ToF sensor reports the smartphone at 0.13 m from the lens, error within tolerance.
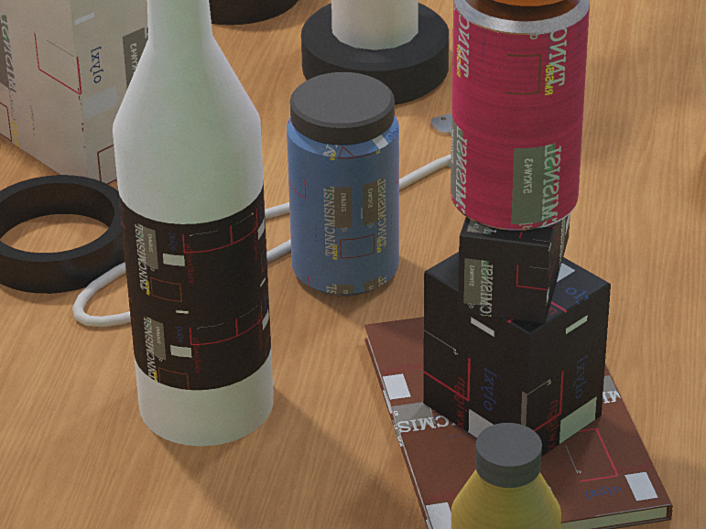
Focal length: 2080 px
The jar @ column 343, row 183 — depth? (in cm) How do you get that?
Real size ≈ 6.5 cm
Opposite edges: (288, 183), (398, 183)
Size in pixels = 398 − 288 = 110 px
Depth = focal length × real size / size in pixels = 2080 × 6.5 / 110 = 122.9 cm
